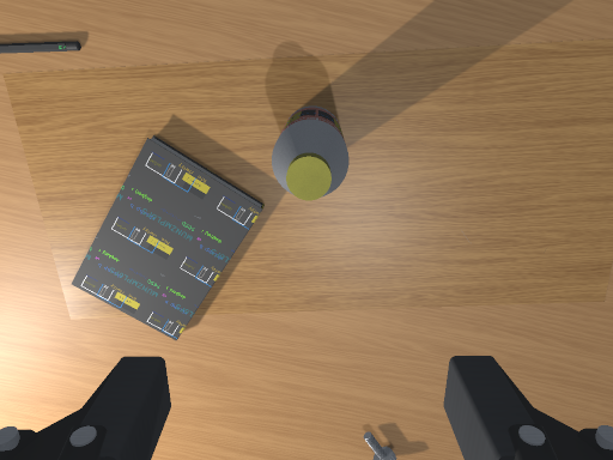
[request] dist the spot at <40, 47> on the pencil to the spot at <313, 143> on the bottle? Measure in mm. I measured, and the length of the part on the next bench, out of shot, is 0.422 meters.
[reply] 304 mm
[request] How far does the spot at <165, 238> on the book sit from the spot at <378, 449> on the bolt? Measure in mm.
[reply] 382 mm
